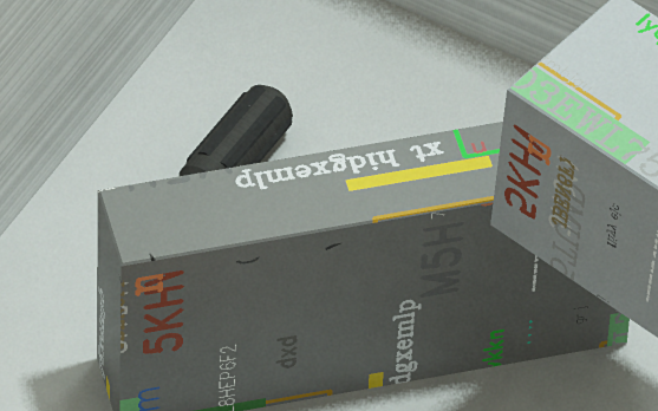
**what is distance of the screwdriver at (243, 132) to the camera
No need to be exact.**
232 cm

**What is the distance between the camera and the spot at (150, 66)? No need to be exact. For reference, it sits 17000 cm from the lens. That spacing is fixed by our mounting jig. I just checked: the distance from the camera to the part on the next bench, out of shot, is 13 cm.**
Roughly 237 cm. The 17000 cm figure must have the wrong number or unit.

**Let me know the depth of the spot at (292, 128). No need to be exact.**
235 cm

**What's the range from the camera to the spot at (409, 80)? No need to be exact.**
237 cm

